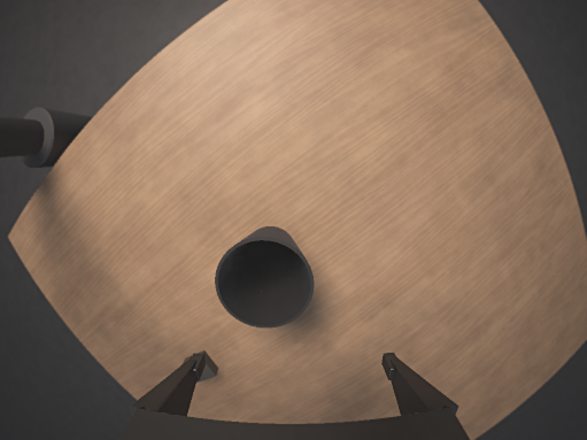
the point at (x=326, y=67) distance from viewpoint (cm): 32.7
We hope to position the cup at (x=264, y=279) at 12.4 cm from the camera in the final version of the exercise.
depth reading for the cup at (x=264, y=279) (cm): 35.3
